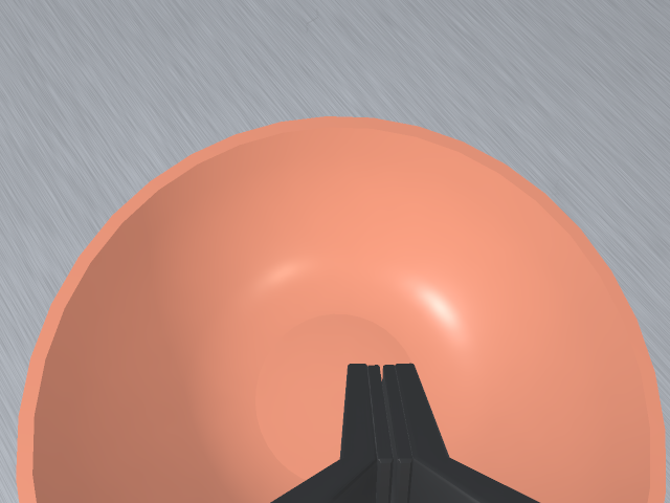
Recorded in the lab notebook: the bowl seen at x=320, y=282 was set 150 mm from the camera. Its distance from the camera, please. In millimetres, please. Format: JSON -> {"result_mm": 150}
